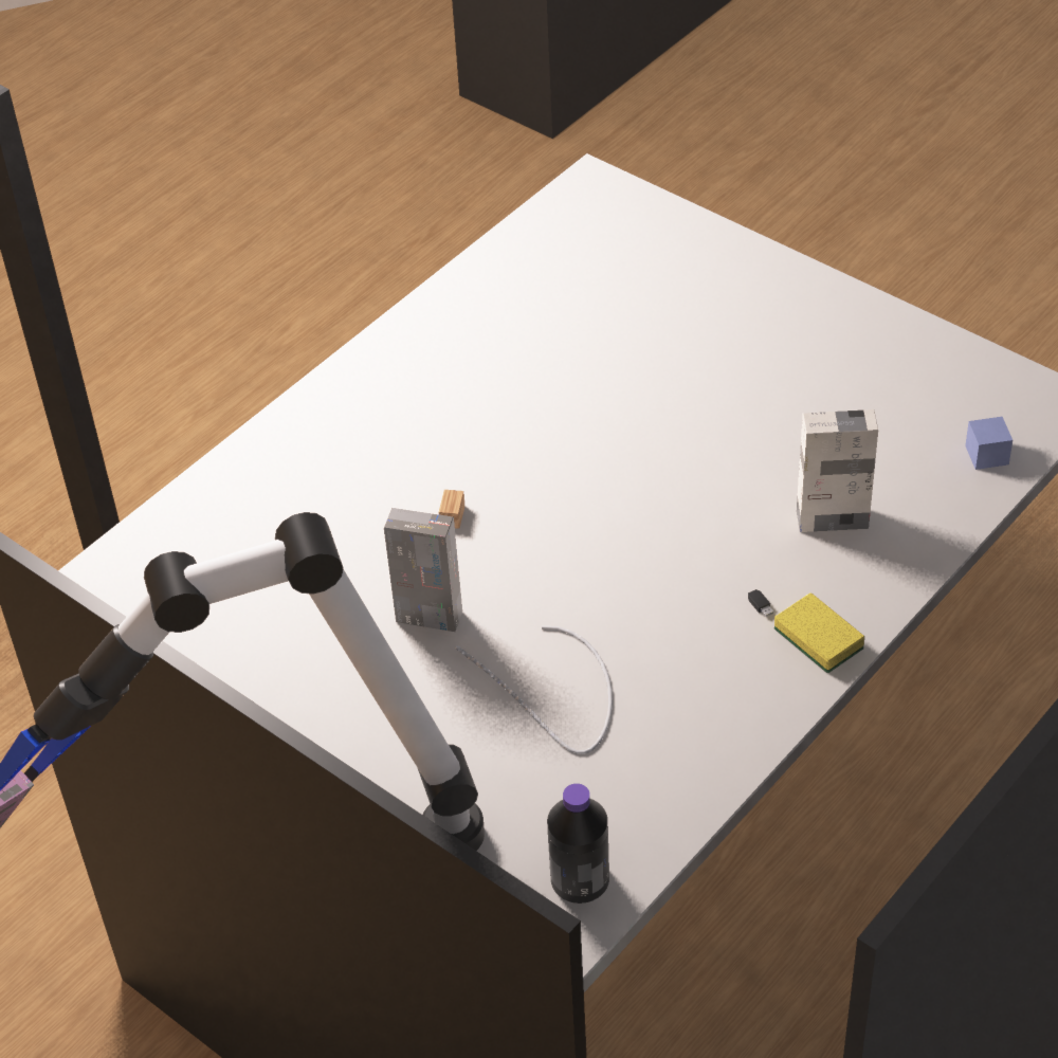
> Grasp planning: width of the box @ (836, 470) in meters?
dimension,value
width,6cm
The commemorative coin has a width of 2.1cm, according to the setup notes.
0.06 m.
